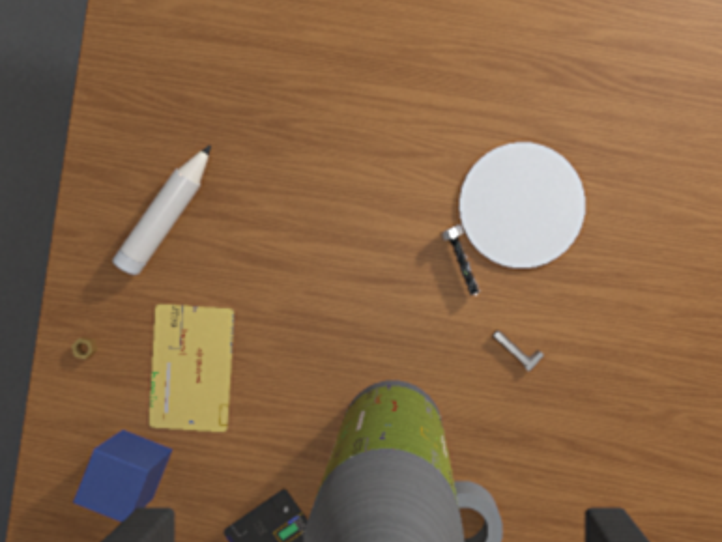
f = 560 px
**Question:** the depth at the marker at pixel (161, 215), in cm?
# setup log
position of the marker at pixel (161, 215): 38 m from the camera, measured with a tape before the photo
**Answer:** Roughly 37.8 centimetres. The 38 m figure must have the wrong number or unit.

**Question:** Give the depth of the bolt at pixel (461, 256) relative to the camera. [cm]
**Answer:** The camera is 37.1 centimetres from the bolt at pixel (461, 256).

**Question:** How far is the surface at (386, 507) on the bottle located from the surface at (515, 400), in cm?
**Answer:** 18.5 centimetres or so.

